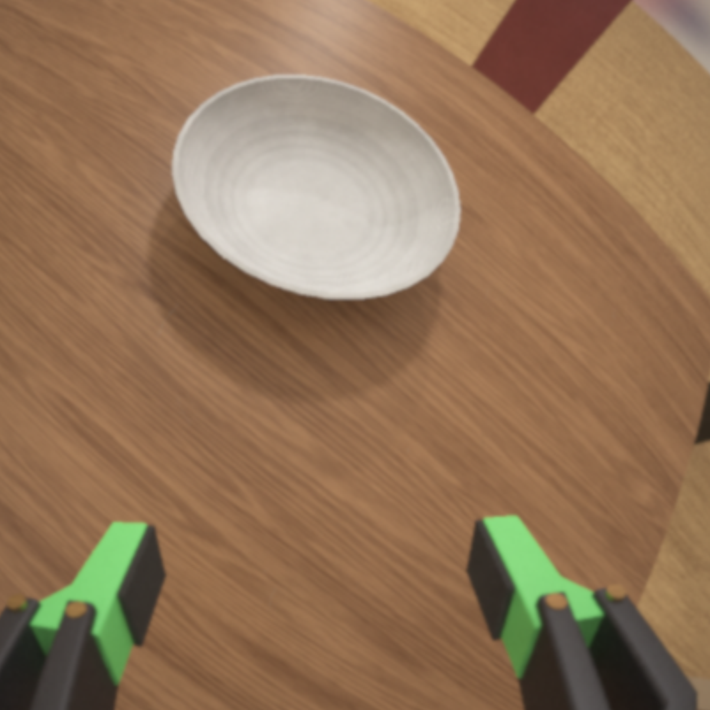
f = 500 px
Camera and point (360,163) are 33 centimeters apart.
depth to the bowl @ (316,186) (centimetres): 31.6
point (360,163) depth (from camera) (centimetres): 33
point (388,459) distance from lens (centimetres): 27.1
